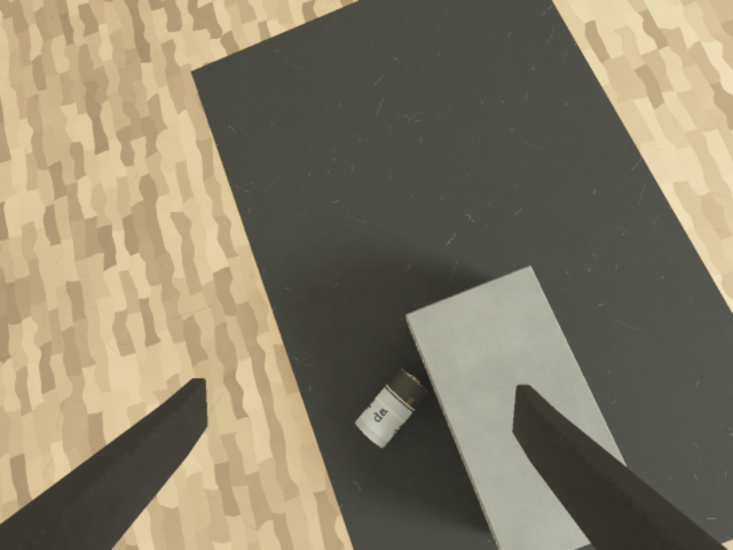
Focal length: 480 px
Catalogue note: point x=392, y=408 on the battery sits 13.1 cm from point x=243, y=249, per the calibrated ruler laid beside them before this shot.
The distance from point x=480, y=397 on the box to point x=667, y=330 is 12.1 cm.
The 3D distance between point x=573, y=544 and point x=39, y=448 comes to 29 cm.
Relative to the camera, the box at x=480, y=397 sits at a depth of 21.5 cm.
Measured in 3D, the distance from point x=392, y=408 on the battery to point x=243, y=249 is 13.1 cm.
